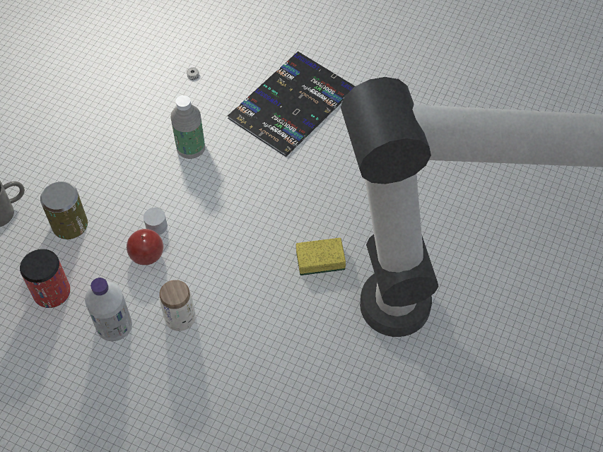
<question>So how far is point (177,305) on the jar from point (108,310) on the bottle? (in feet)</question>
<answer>Approximately 0.4 feet.</answer>
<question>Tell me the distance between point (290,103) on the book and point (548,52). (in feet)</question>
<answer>Around 2 feet, point to point.</answer>
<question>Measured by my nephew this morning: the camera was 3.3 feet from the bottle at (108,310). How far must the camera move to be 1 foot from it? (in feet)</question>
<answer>That comes to 2.3 feet.</answer>
